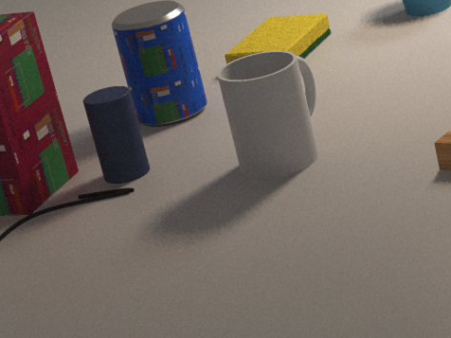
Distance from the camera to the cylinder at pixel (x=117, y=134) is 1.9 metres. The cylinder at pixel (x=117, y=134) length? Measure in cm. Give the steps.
Depth = 190.0 cm, as given
Opposite edges: (104, 88), (128, 181)
Apparent size = √((128 − 104)² + (181 − 88)²) = 96 px
Focal length ≈ 1780 px
True size = depth × apparent size / focal length = 190.0 × 96 / 1780 = 10.2 cm
